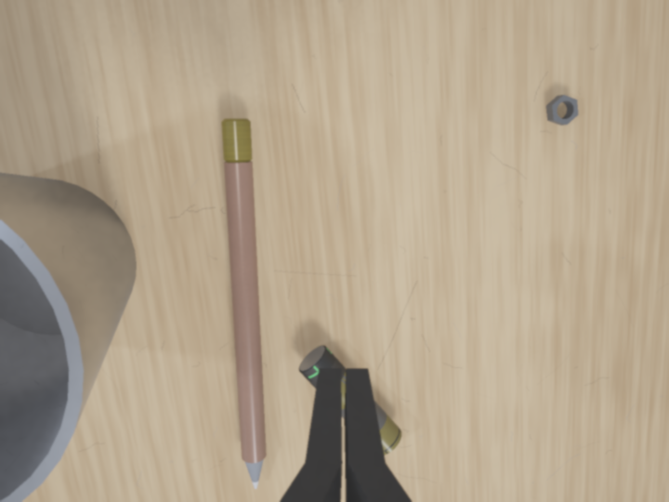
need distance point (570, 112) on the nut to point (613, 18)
3.7 cm.
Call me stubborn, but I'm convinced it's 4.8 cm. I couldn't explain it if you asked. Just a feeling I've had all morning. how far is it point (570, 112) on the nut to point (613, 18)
3.7 cm.
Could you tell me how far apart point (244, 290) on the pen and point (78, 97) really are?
8.9 cm.
